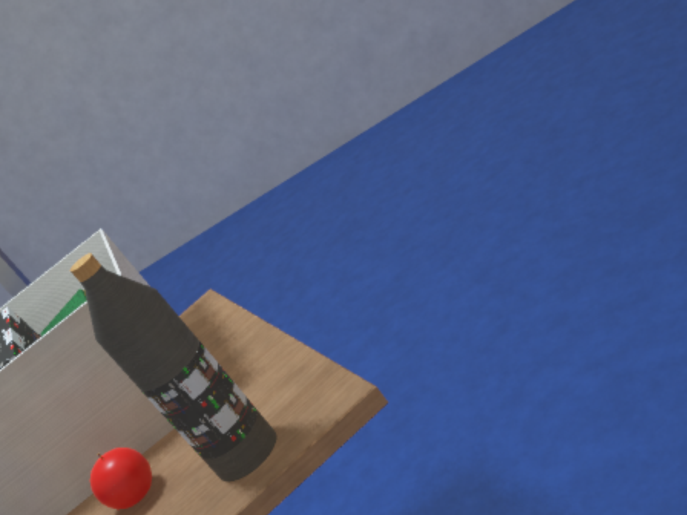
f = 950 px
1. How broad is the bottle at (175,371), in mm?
84 millimetres
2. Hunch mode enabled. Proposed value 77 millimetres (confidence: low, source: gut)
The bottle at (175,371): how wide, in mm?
84 millimetres
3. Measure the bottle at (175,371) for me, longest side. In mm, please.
316 millimetres
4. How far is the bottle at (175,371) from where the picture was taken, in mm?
1056 millimetres
